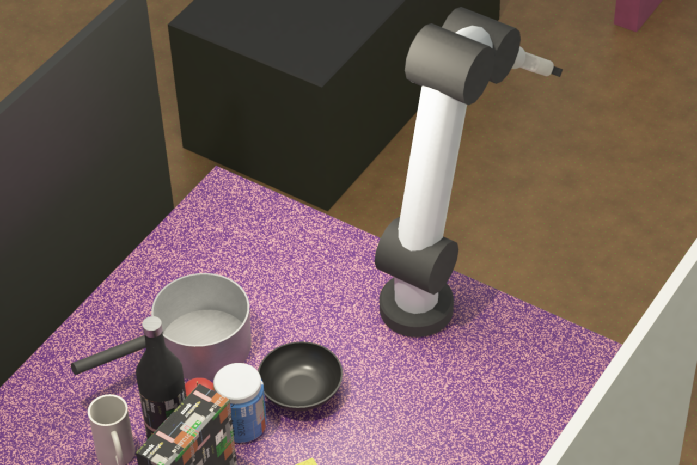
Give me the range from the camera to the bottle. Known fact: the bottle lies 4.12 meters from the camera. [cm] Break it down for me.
Depth = 412.0 cm (from the question)
No estimate is needed, so the answer is 412.0 cm.
